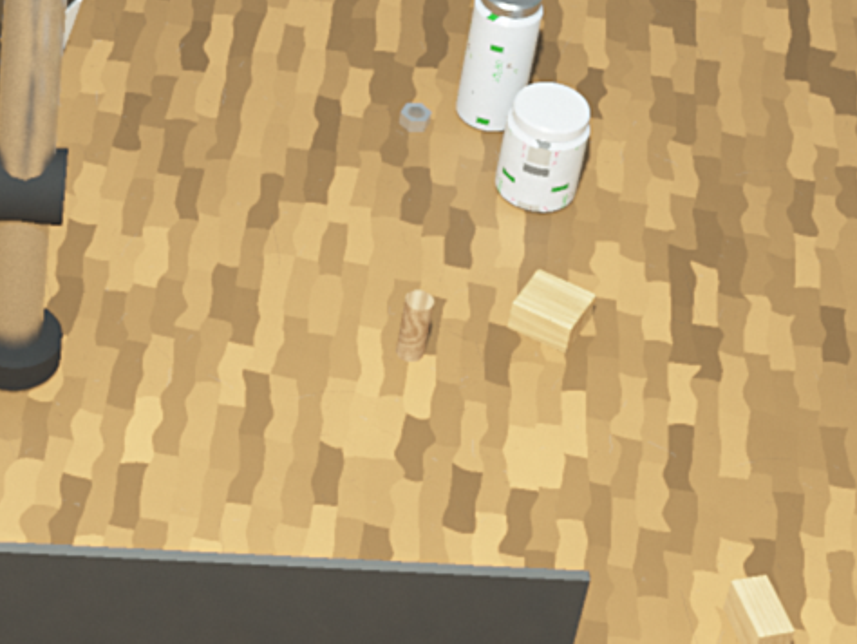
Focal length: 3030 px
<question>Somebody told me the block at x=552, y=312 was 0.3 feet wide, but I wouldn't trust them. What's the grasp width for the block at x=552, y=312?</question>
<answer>0.2 feet</answer>
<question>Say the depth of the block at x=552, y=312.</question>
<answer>8.7 feet</answer>
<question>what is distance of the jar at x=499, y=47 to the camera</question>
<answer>9.2 feet</answer>
